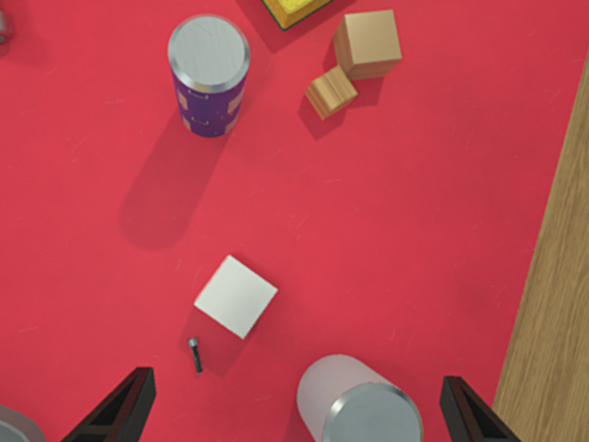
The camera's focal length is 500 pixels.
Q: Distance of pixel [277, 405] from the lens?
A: Pixel [277, 405] sits about 44.5 cm away.
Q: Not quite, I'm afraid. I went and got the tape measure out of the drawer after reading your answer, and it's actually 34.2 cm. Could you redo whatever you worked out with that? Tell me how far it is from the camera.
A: Depth: 34.2 cm.
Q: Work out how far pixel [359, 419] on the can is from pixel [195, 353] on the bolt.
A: It comes to 12.1 cm.
